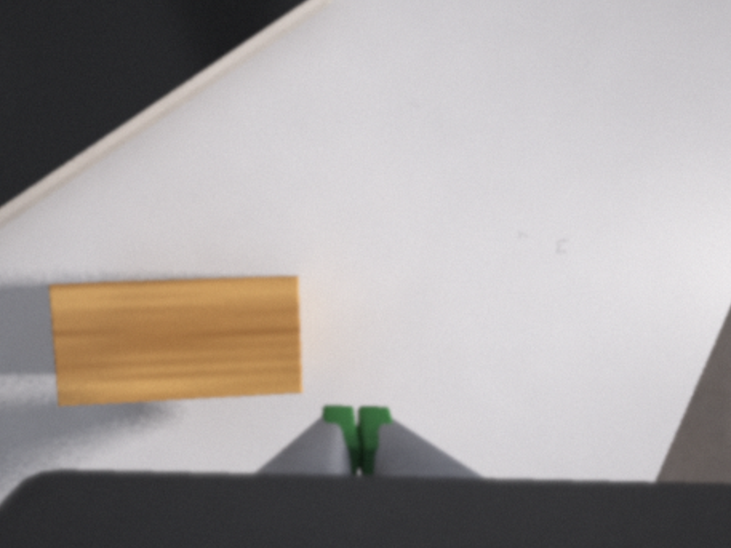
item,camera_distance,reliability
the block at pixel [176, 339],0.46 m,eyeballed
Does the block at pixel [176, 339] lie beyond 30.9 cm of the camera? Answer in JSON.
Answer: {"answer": false}
